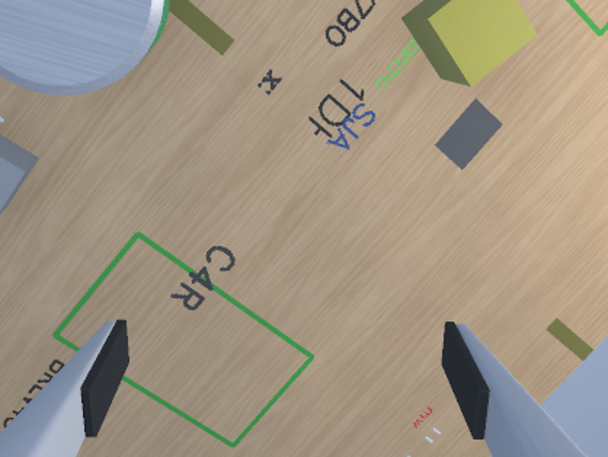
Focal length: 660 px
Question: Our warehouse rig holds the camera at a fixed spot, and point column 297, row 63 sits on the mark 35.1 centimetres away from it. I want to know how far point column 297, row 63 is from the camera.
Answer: That's 35.1 centimetres.

